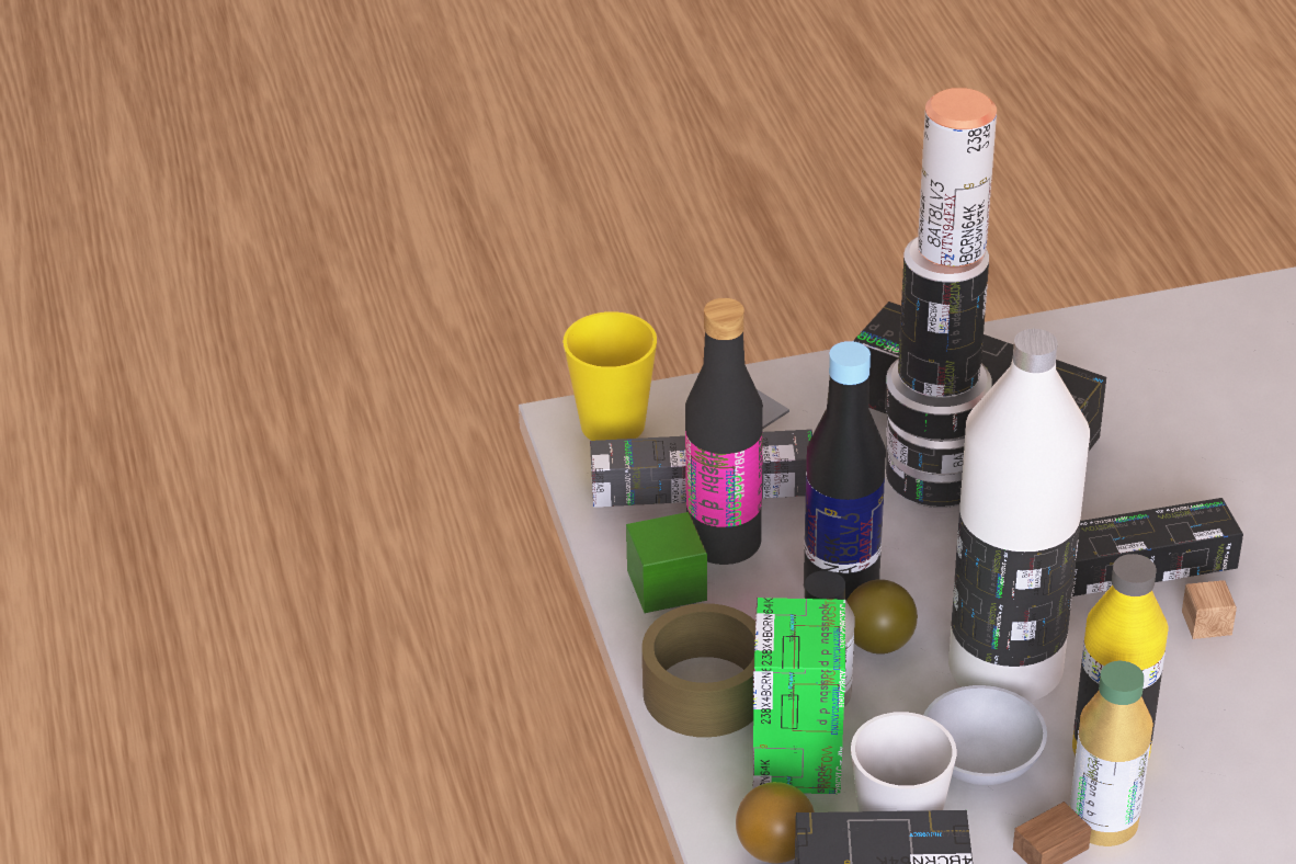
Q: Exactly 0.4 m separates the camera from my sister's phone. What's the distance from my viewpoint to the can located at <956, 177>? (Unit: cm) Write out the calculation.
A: Real span ~ 5.2 cm
Opposite edges: (921, 175), (990, 179)
Apparent span = sqrt((990 - 921)**2 + (179 - 175)**2) = 69 px
Focal length ~ 2720 px
Distance from the camera = focal length * real span / apparent span = 2720 * 5.2 / 69 = 205.0 cm
